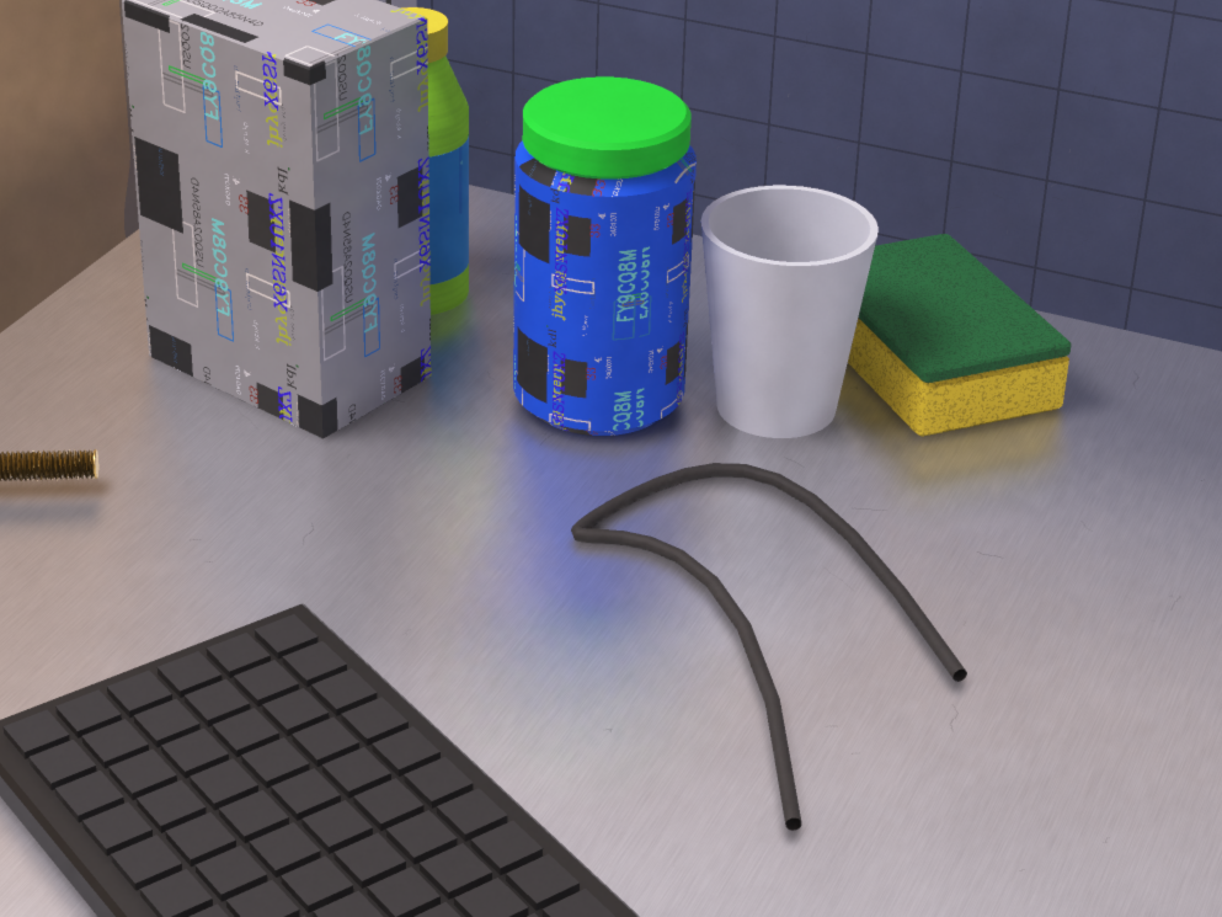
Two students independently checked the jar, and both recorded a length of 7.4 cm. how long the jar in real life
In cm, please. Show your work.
Real span ≈ 7.4 cm (your figure)
No estimate is needed, so the answer is 7.4 cm.
